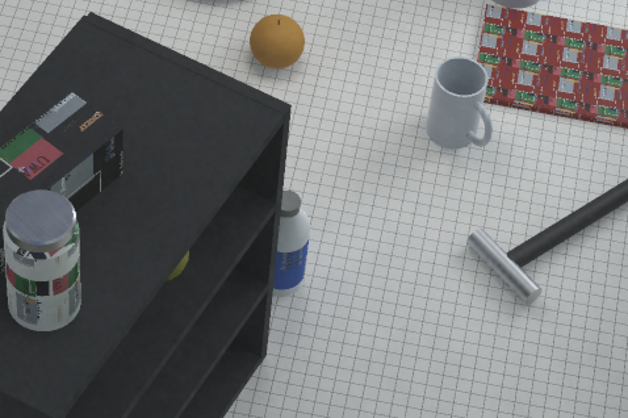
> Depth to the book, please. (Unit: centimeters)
279 centimeters
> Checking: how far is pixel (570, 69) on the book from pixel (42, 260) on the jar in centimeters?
112 centimeters
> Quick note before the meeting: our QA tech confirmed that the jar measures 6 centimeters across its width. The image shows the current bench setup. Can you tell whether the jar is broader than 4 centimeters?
yes
